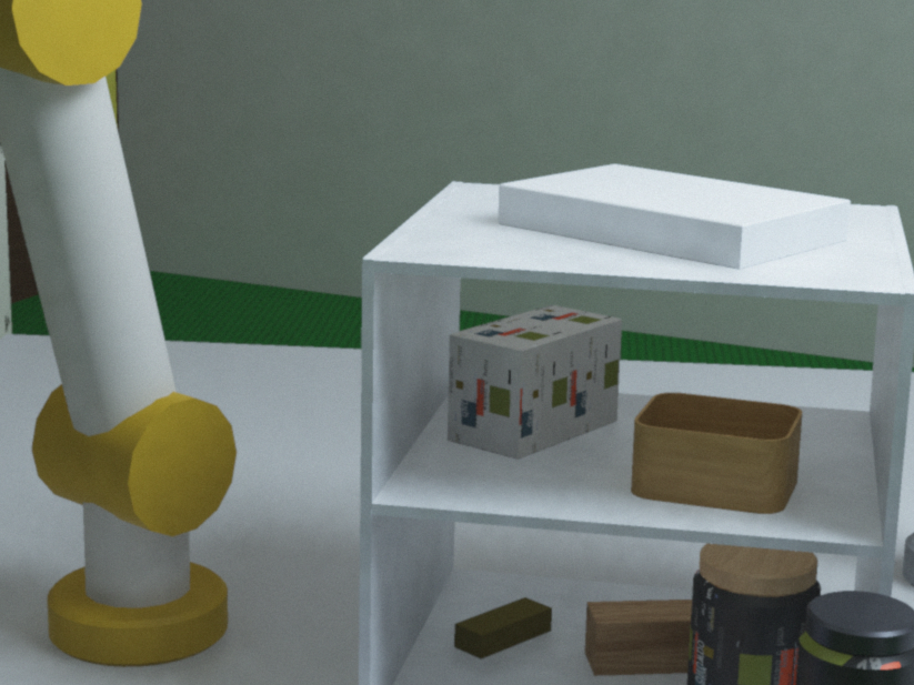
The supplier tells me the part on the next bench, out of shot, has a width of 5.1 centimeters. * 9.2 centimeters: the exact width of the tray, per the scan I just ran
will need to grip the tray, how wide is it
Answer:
9.2 centimeters wide.
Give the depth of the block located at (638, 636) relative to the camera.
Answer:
110.9 centimeters from the camera.
